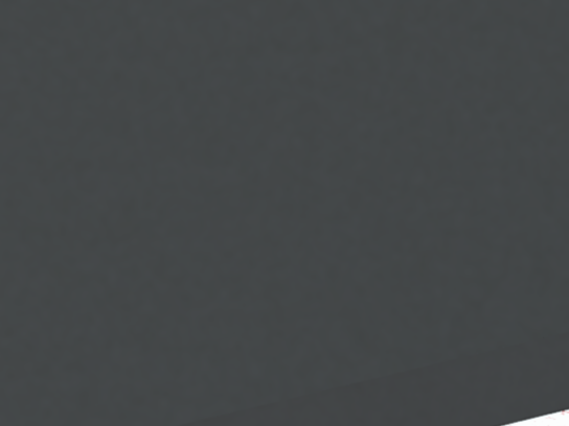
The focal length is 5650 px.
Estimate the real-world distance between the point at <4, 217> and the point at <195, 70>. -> 3cm or so.
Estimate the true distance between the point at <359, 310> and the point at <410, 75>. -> Approximately 3cm.
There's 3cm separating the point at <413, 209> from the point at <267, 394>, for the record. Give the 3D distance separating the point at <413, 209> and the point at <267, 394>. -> I get 3cm.
